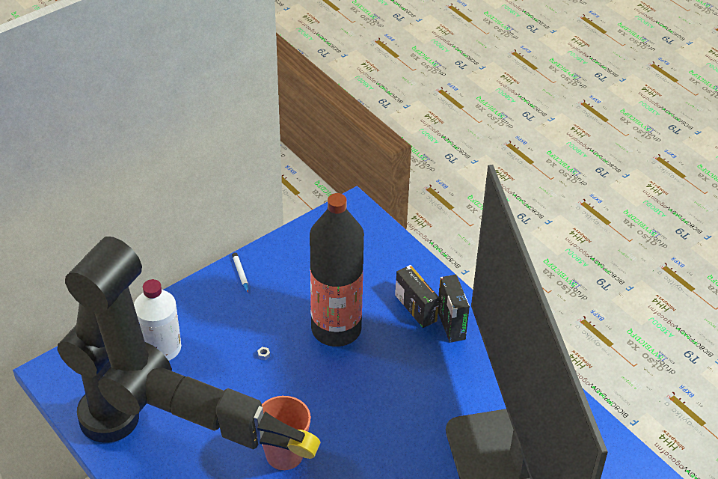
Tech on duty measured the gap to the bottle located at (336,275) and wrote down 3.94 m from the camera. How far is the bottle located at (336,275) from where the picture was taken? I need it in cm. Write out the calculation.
Depth = 394.0 cm (from the question)
No estimate is needed, so the answer is 394.0 cm.
